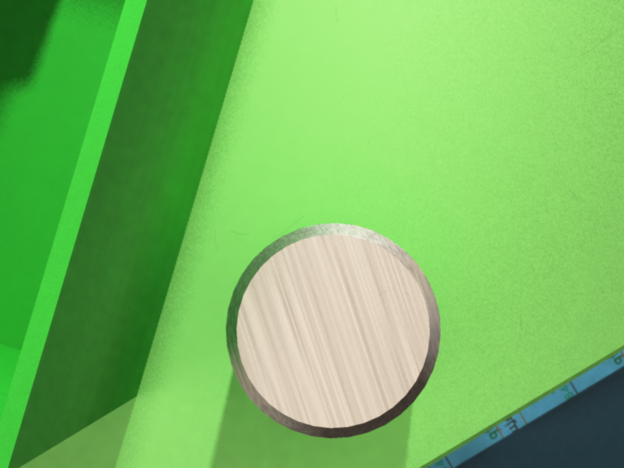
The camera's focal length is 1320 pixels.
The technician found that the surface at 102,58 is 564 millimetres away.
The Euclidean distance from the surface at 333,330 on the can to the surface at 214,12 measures 119 millimetres.
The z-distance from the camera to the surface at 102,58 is 564 millimetres.
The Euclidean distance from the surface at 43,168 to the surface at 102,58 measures 53 millimetres.
